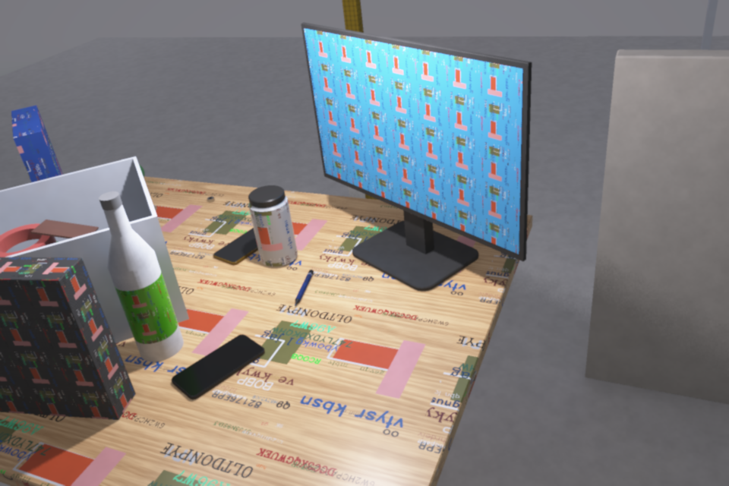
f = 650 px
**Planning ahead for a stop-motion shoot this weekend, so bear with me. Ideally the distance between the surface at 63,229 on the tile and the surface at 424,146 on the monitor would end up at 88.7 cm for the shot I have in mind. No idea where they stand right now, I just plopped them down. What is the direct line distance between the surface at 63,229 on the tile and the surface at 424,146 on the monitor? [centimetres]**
67.2 cm

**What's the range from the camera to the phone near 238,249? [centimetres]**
138.7 cm

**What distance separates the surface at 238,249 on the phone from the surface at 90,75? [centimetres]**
496.5 cm

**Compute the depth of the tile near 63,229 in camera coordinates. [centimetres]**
118.2 cm

